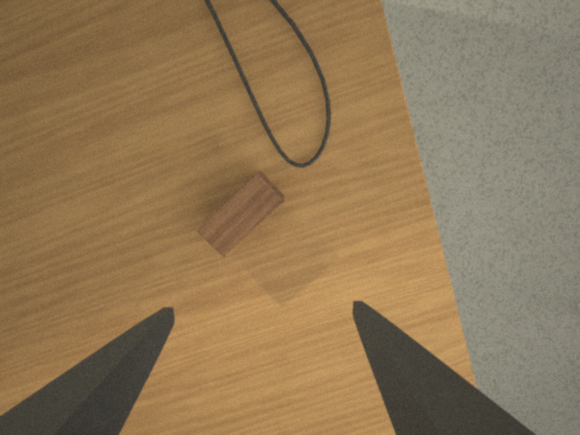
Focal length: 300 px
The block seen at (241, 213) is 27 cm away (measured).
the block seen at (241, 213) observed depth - 27 cm
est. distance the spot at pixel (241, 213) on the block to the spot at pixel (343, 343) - 20 cm
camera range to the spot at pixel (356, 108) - 29 cm
